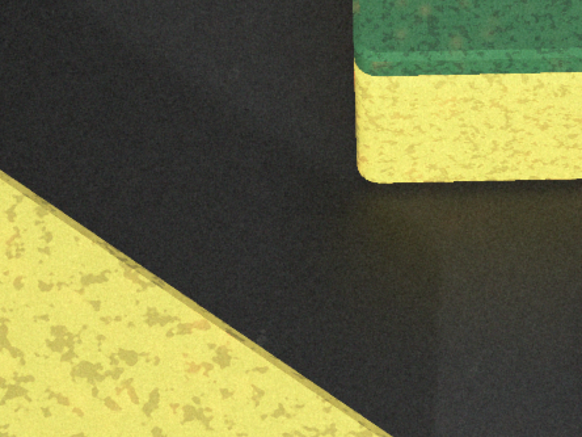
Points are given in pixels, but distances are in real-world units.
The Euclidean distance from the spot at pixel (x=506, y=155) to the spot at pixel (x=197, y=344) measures 64 millimetres.
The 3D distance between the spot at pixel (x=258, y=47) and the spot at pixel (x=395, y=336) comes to 57 millimetres.
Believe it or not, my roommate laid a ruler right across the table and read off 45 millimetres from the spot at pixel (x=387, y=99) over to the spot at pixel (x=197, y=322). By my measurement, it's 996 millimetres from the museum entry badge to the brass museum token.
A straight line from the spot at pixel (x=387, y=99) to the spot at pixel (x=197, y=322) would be 45 millimetres long.
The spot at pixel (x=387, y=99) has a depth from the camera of 540 millimetres.
